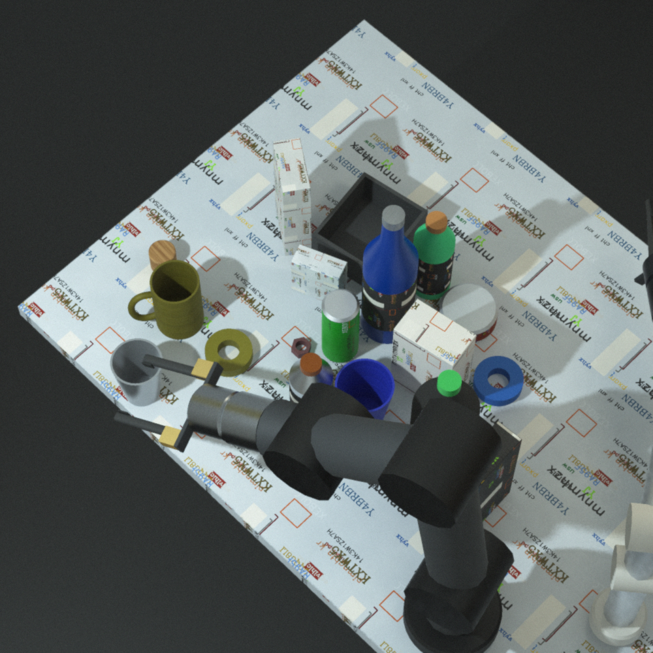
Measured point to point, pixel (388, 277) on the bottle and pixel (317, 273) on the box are 0.17 m apart.
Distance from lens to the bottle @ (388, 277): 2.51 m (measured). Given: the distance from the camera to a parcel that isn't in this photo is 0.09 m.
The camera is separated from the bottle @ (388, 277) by 2.51 m.
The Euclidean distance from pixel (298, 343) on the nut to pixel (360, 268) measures 0.14 m.
